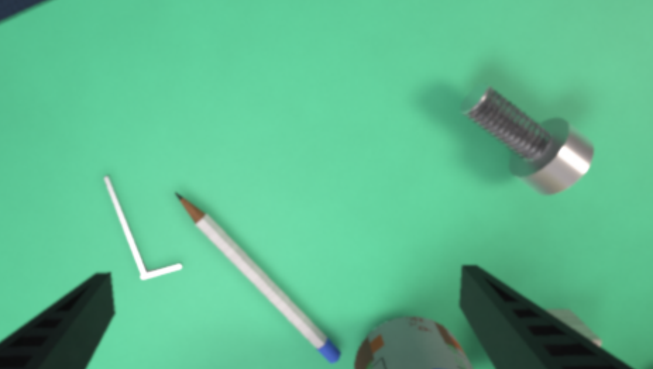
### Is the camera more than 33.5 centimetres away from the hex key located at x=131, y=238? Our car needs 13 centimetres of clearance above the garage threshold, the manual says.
no

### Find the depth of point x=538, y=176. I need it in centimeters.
26.3

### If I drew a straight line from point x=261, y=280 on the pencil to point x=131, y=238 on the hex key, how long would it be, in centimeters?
7.8

